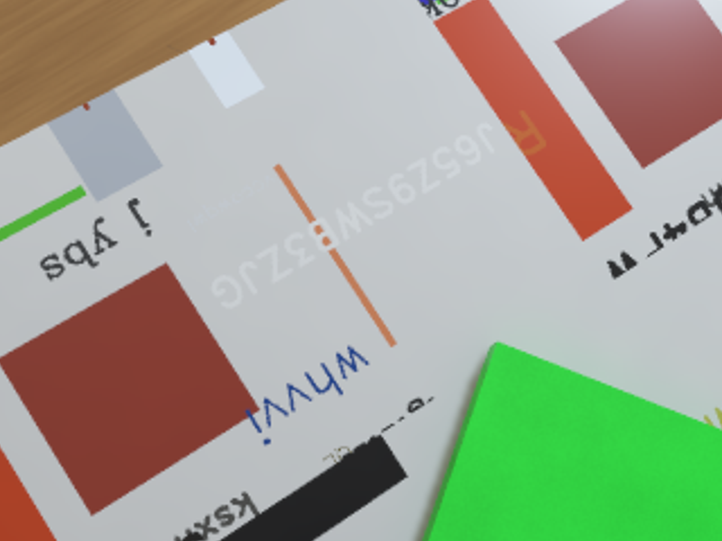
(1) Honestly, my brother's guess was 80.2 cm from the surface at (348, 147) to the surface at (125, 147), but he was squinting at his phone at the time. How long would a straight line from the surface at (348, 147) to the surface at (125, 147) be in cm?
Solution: 5.2
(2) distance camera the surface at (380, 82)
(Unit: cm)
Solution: 25.7
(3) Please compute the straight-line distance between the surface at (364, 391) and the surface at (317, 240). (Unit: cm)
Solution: 3.8
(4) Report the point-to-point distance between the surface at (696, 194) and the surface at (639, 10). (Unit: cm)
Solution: 5.2
